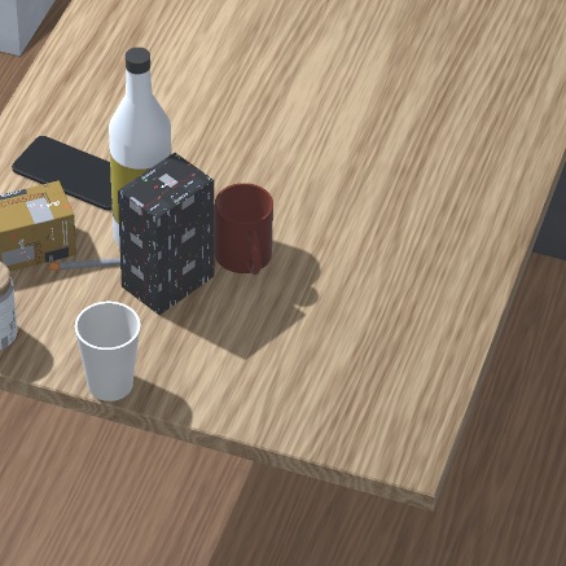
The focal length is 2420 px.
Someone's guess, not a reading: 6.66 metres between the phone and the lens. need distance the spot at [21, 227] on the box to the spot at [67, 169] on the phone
about 0.19 metres
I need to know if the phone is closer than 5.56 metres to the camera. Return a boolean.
true
